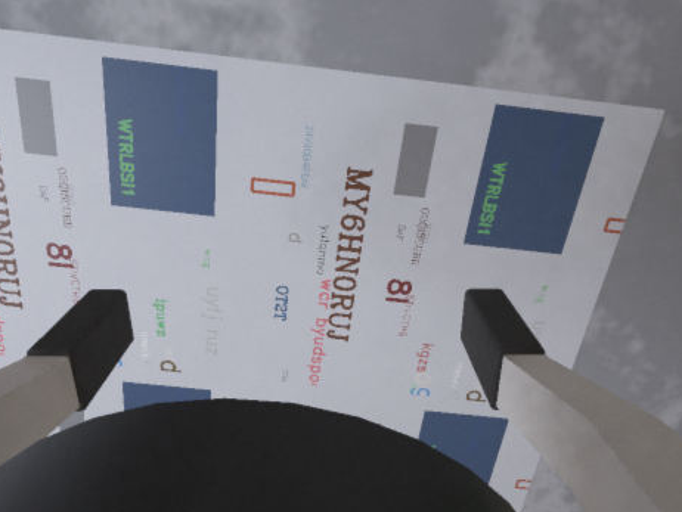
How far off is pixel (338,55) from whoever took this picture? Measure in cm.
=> approx. 16.6 cm
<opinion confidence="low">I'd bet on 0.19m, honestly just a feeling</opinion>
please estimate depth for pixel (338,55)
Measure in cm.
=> approx. 16.6 cm
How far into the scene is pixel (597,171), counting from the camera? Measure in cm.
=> approx. 18.3 cm
